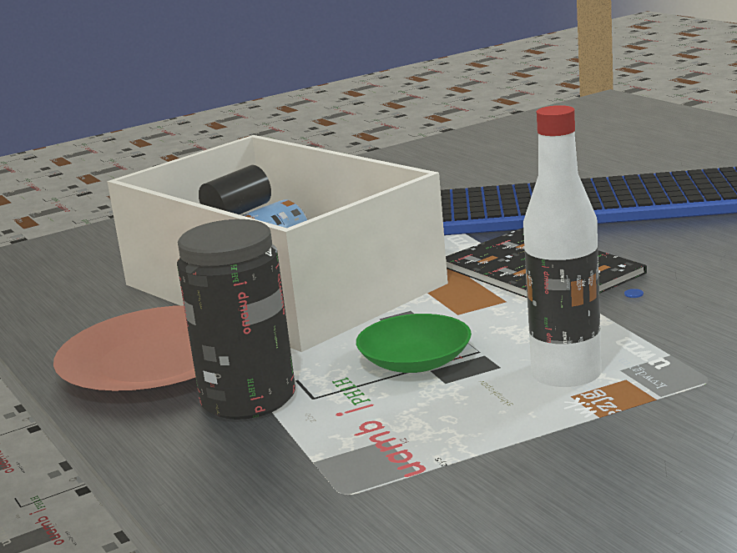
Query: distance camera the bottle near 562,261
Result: 99.4 cm
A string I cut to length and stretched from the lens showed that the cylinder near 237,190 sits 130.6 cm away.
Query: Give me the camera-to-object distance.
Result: 130.6 cm
